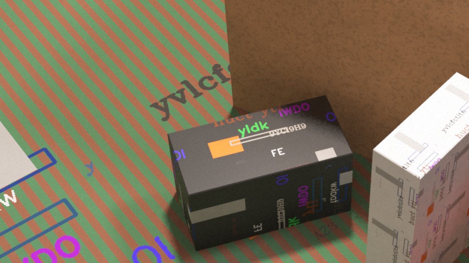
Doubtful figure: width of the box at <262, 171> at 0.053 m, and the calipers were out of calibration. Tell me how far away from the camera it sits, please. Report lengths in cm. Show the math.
Physical size ≈ 9.3 cm
Edges: (249, 114), (279, 229)
Size in the image = √((279 − 249)² + (229 − 114)²) = 119 px
Focal length ≈ 1110 px
Distance from the camera = focal length × physical size ÷ size in the image = 1110 × 9.3 ÷ 119 = 86.7 cm
